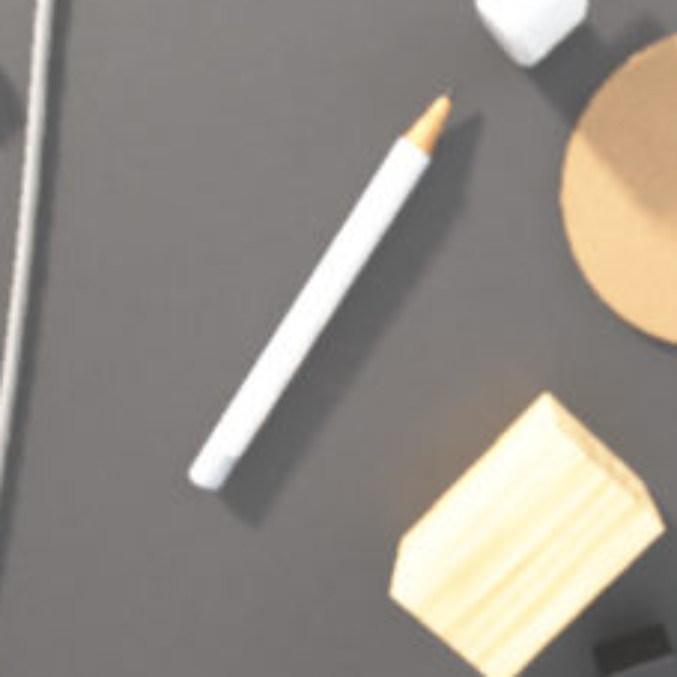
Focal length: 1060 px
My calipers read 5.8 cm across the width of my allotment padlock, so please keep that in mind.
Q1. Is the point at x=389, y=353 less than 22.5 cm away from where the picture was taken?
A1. no

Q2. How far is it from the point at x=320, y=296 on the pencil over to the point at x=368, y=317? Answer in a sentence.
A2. The vector from the point at x=320, y=296 on the pencil to the point at x=368, y=317 has a length of 1.8 cm.

